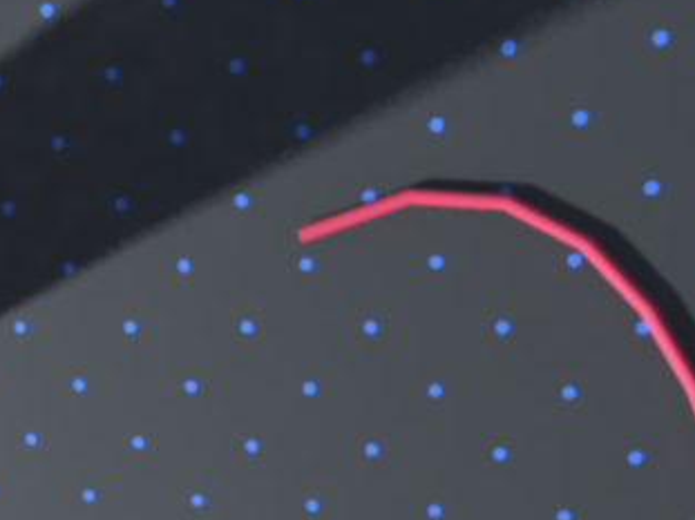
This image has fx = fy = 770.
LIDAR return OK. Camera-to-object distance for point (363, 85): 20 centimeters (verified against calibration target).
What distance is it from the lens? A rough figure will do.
20 centimeters.
